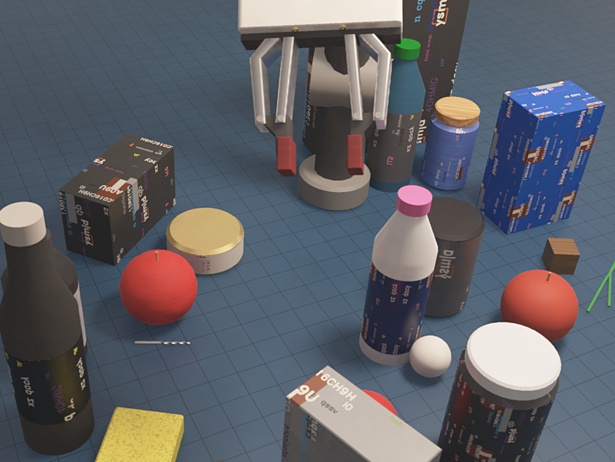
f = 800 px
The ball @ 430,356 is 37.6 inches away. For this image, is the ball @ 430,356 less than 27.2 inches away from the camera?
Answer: No.
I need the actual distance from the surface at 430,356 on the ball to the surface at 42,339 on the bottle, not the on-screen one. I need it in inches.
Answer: 17.5 inches.
